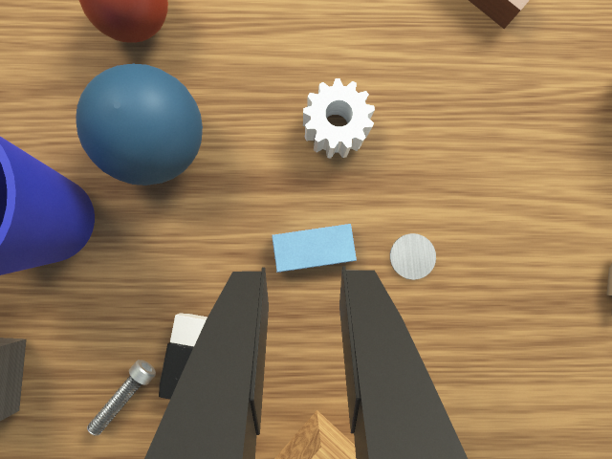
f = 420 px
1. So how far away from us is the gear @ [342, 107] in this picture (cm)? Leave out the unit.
22.3
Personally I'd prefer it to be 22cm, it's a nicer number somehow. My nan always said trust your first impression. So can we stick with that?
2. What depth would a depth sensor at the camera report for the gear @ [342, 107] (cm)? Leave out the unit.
22.3
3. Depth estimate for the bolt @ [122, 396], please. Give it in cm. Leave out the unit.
21.3
